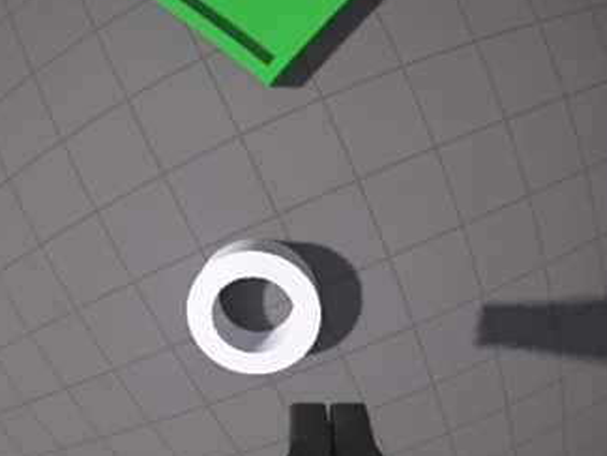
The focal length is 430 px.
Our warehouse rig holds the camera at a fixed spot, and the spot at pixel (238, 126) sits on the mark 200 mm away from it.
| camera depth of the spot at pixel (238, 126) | 200 mm. |
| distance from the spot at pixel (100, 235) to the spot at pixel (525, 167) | 230 mm. |
